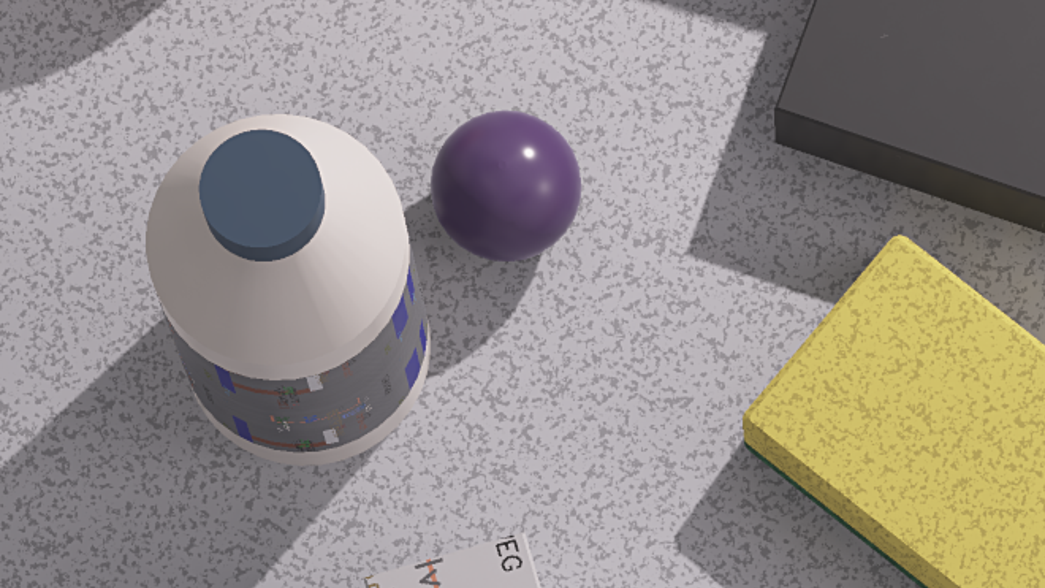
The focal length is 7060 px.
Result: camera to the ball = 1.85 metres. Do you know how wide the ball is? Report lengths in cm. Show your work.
Depth ~ 185.0 cm, as given
Edges: (431, 185), (580, 185)
Size in pixels = 580 - 431 = 149 px
Physical size = depth * size in pixels / focal length = 185.0 * 149 / 7060 = 3.9 cm
